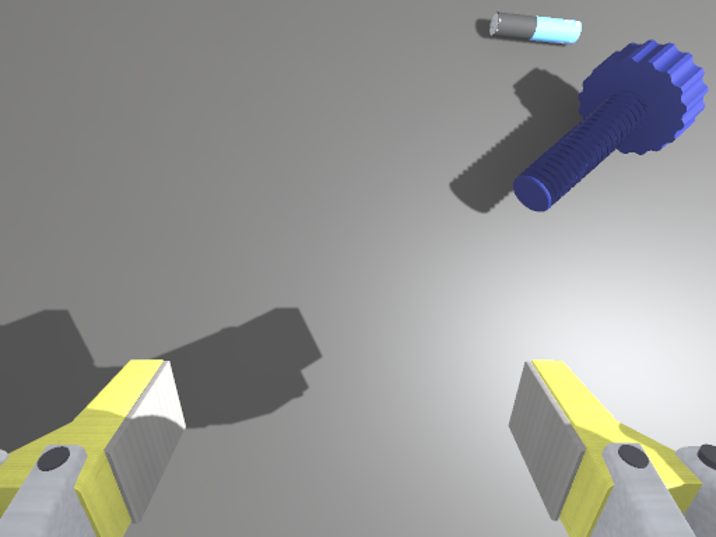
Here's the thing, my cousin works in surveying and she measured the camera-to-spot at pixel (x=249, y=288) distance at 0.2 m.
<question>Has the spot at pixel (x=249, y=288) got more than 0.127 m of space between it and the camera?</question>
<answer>yes</answer>
